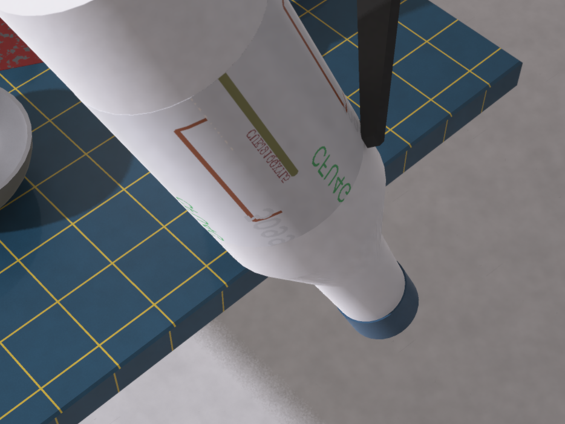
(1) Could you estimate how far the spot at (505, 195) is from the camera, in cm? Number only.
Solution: 167.5
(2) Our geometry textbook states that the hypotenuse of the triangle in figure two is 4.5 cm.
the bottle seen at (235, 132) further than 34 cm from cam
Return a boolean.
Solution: false
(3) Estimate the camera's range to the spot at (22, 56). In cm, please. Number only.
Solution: 83.5
